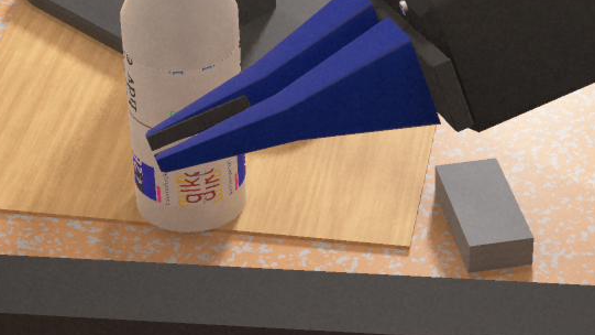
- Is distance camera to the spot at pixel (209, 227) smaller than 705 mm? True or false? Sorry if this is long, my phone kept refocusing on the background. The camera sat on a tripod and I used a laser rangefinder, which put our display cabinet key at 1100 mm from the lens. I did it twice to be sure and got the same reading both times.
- False
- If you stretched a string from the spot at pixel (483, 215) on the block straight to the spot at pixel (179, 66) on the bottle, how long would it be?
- 156 mm
